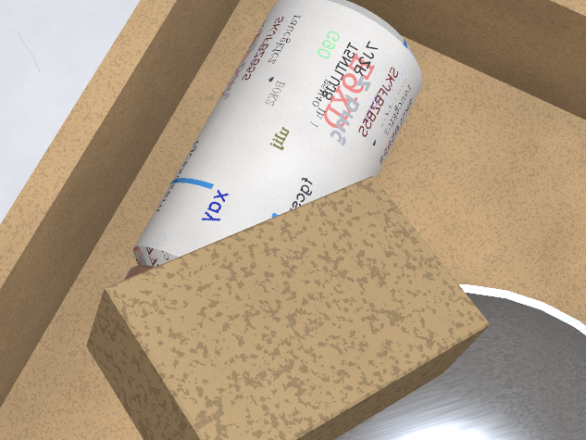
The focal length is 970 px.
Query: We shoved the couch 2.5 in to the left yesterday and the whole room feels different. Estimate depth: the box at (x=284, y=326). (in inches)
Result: 11.2
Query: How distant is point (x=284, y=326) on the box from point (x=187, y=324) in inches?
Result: 1.1
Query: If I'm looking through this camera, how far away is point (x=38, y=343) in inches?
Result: 15.4
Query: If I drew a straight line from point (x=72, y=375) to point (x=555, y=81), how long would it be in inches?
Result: 9.2
